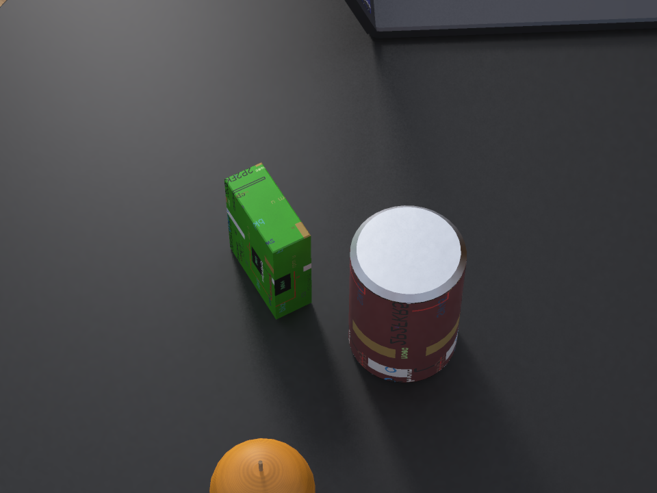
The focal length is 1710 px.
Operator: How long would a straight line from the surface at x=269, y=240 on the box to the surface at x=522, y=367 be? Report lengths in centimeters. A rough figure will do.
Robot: 20
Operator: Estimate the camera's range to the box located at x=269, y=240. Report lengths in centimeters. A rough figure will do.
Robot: 111
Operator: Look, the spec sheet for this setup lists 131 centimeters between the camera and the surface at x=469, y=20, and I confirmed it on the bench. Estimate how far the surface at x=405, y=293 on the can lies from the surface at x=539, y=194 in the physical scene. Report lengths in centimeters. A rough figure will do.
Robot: 22
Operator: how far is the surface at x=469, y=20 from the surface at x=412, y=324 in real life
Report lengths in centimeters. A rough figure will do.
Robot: 32
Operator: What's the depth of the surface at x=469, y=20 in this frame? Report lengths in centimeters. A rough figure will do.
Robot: 131
